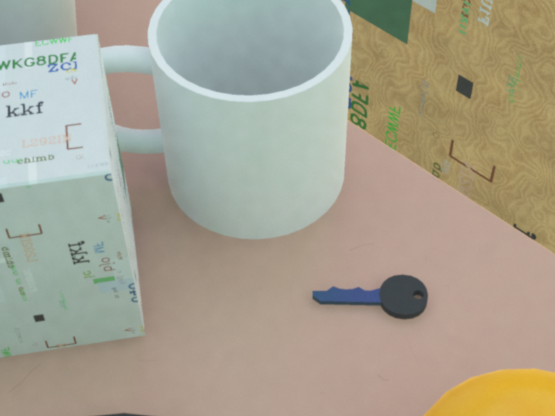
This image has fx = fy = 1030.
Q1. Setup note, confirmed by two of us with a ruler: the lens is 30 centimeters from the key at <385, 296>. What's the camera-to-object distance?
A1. 30 centimeters

